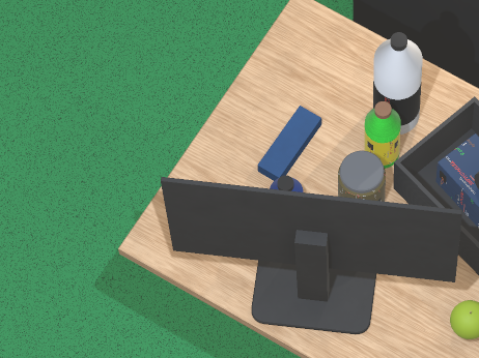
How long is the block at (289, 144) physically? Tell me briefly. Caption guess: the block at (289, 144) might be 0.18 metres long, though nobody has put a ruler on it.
Probably 0.15 metres.
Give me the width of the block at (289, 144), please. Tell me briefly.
Something like 0.06 metres.
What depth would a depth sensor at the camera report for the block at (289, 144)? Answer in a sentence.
Its depth is about 4.64 metres.
